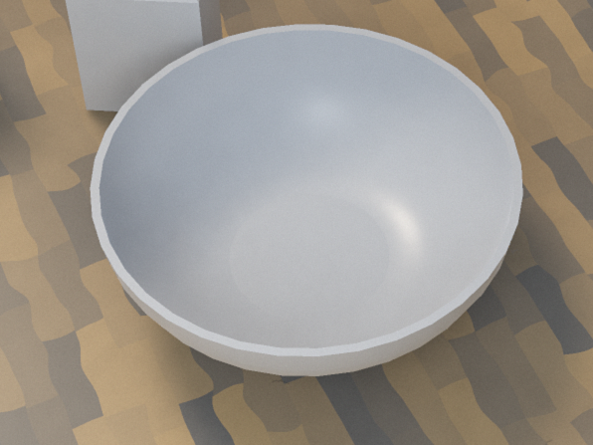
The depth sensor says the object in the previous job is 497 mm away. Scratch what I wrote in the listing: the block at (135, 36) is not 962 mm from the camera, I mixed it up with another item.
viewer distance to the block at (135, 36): 598 mm
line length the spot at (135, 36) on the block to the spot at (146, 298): 122 mm
